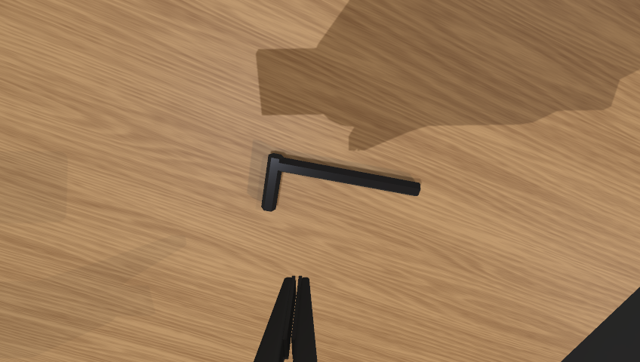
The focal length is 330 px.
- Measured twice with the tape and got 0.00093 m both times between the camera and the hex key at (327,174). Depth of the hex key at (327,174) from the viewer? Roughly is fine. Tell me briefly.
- I think there's been a mix-up: it looks like 0.19 m, not 0.00093 m.
